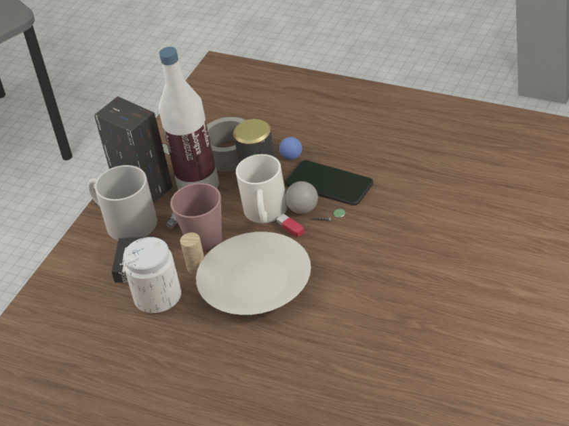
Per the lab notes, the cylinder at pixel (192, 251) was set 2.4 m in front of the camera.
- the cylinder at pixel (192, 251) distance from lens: 2.4 m
